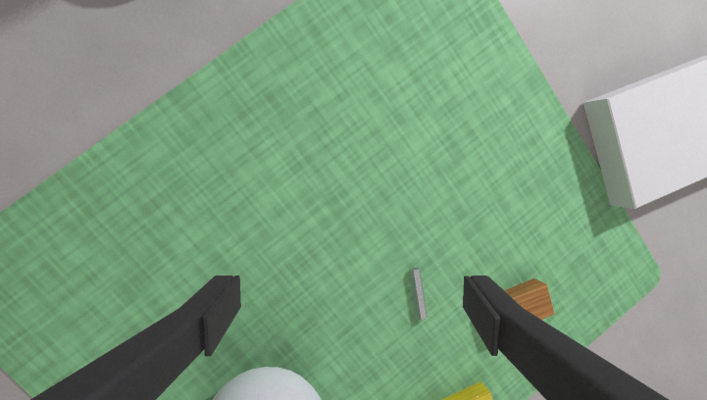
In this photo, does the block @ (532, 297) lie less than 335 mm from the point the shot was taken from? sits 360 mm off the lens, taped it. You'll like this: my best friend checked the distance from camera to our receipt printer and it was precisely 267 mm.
Nope.

